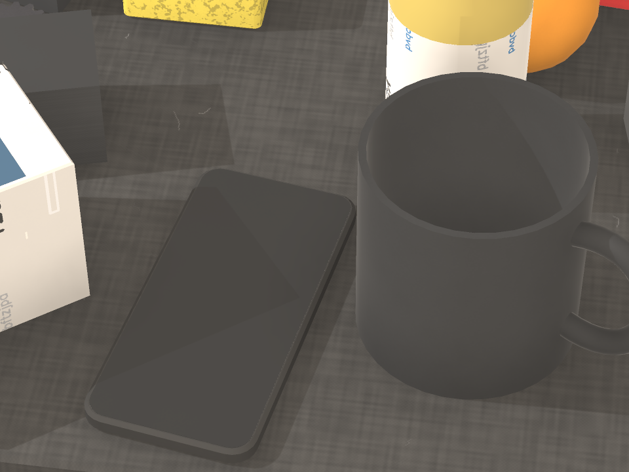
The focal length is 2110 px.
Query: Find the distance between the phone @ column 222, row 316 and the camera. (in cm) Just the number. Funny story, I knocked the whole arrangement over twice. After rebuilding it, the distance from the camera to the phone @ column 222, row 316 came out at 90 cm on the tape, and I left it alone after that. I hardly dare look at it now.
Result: 90
